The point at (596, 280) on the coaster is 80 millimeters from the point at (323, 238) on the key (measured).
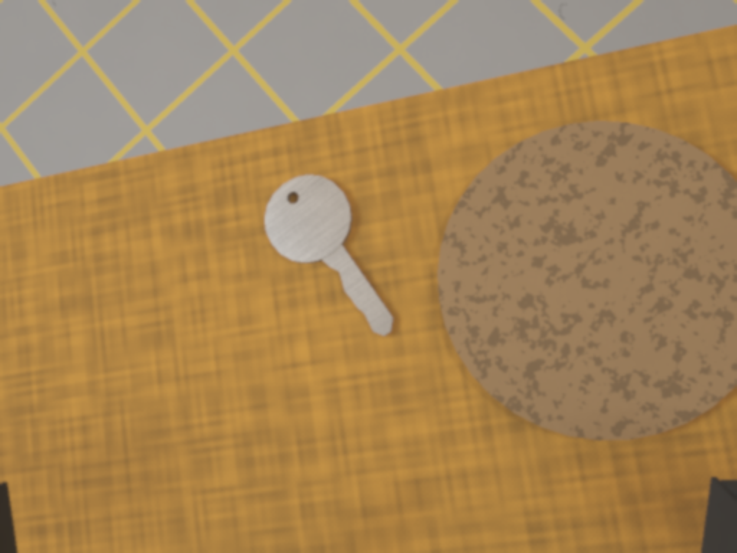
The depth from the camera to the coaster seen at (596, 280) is 181 millimeters.
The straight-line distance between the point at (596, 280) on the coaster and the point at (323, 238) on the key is 80 millimeters.
